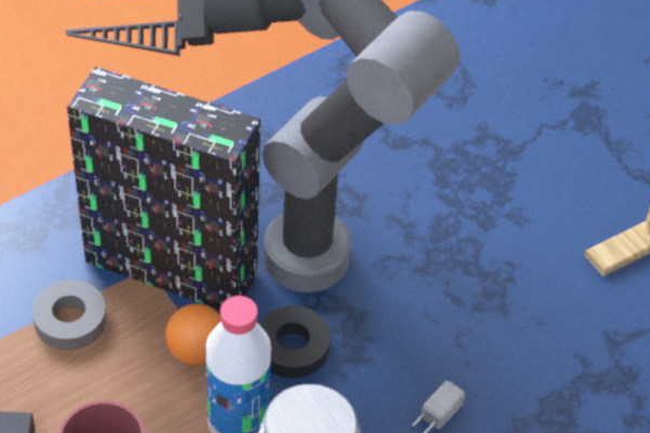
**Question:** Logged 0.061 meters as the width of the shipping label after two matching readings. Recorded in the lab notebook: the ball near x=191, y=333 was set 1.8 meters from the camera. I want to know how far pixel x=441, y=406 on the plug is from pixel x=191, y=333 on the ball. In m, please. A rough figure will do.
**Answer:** 0.3 meters.

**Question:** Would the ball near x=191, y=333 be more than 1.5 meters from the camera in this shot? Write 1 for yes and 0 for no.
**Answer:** 1

